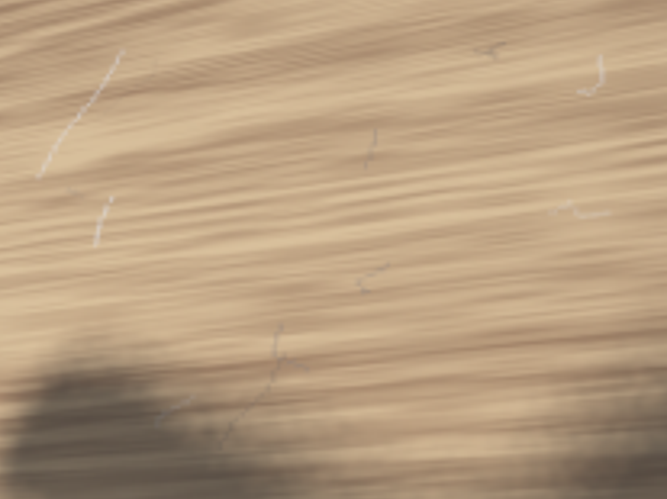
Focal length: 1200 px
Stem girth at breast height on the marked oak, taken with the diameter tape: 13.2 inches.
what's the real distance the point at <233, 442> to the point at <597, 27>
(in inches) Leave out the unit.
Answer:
2.9
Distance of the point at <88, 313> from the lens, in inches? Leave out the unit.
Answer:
6.1
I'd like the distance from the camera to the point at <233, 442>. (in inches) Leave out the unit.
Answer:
5.4
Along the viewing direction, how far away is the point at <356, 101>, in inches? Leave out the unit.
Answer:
6.5
